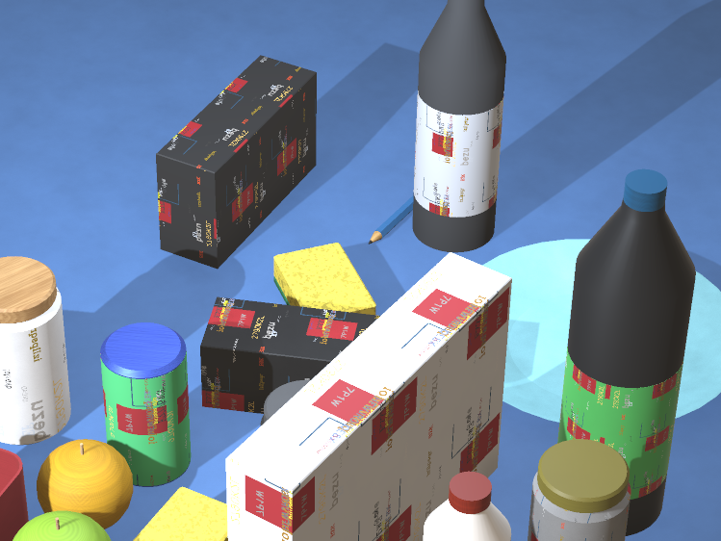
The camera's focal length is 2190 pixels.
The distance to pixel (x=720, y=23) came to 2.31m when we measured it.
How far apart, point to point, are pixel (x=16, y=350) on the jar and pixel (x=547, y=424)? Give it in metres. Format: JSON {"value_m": 0.44}
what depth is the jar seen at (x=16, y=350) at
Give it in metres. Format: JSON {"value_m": 1.71}
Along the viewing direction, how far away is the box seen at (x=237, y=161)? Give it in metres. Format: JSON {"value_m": 1.93}
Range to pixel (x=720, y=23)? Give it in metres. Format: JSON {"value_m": 2.31}
